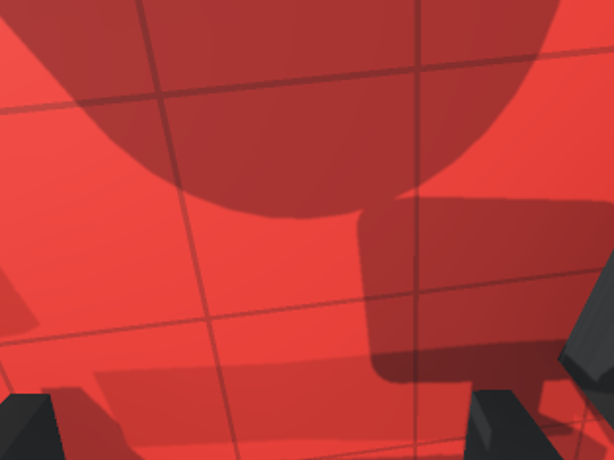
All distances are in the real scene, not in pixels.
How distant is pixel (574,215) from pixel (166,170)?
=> It comes to 7.4 centimeters.
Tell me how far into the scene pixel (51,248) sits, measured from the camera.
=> Around 10.1 centimeters.
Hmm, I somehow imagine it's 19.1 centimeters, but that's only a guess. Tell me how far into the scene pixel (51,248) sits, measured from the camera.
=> The camera is 10.1 centimeters from pixel (51,248).
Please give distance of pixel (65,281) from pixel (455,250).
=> Roughly 7.2 centimeters.
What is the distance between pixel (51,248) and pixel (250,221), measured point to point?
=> Around 3.5 centimeters, point to point.
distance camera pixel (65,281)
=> It's 10.3 centimeters away.
